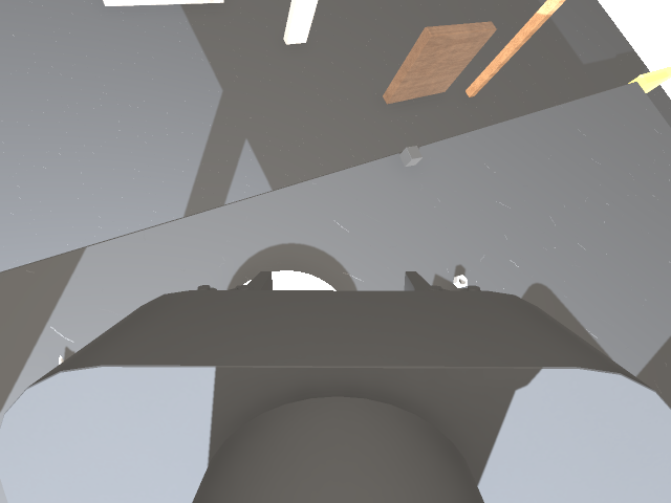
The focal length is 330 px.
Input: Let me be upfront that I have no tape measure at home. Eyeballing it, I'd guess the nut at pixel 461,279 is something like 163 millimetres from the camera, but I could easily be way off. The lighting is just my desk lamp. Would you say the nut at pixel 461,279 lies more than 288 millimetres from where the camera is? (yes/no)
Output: yes
